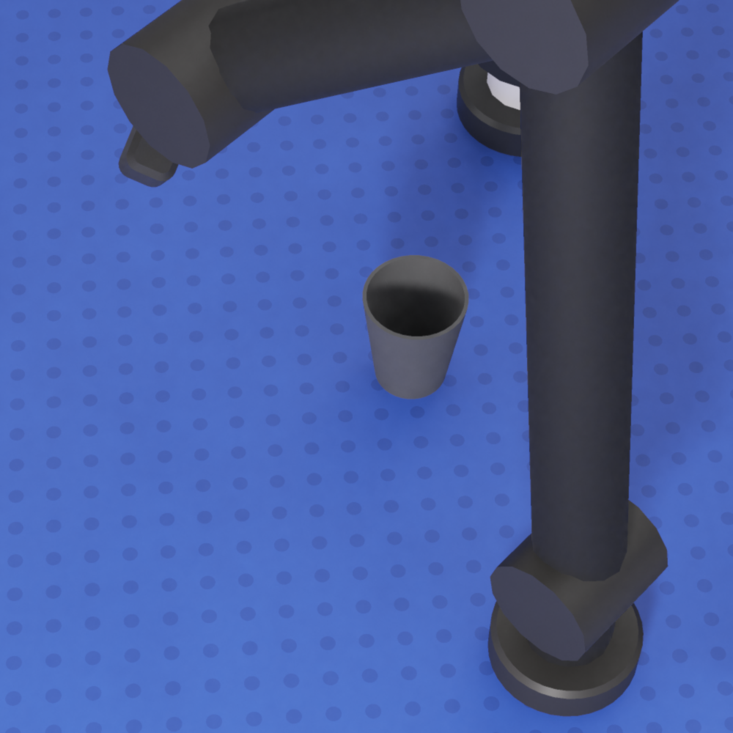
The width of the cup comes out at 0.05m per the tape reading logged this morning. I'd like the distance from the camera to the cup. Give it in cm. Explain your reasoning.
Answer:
Real size: about 5.0 cm, as given
Endpoints: (369, 334), (464, 318)
Size in pixels = sqrt((464 - 369)^2 + (334 - 318)^2) = 96 px
Focal length: about 2130 px
Distance from the camera = focal length * real size / size in pixels = 2130 * 5.0 / 96 = 110.9 cm
